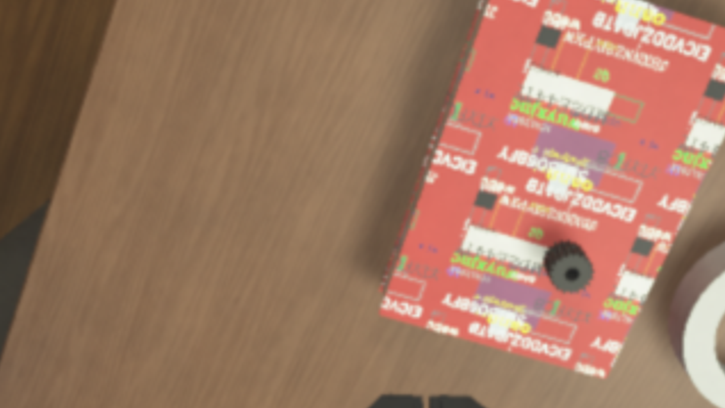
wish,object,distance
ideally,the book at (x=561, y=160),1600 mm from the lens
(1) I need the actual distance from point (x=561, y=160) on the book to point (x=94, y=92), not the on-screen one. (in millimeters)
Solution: 248 mm
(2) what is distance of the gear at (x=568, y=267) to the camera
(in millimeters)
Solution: 376 mm
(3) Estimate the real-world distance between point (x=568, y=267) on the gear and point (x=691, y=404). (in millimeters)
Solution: 155 mm
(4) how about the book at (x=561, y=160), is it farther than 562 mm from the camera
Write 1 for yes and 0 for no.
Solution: 0
